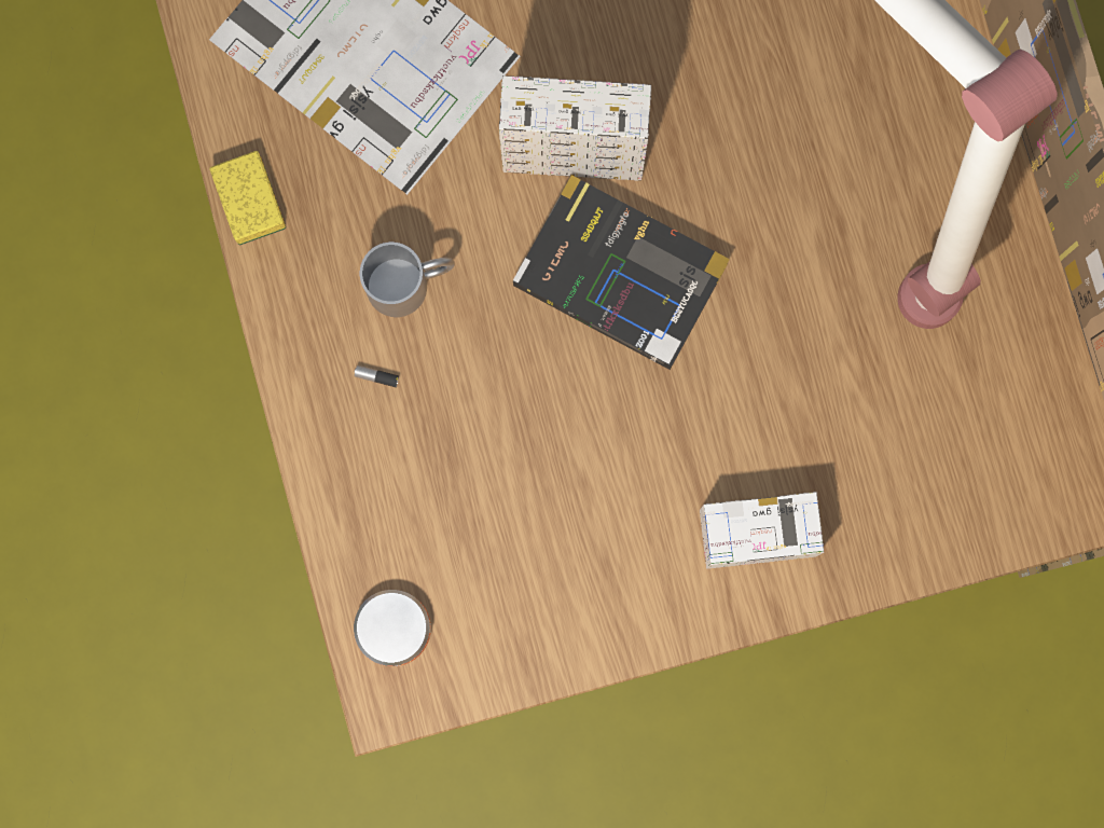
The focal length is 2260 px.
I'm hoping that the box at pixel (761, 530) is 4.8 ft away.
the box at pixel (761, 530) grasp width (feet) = 0.2
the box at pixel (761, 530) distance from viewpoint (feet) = 8.2
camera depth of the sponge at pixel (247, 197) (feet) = 8.5
